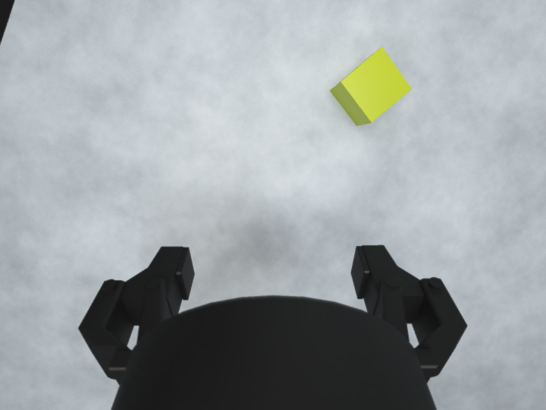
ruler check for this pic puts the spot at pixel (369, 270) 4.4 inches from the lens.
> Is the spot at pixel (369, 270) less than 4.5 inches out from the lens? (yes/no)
yes
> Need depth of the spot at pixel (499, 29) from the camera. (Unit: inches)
12.2
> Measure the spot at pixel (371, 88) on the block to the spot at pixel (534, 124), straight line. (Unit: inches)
7.6
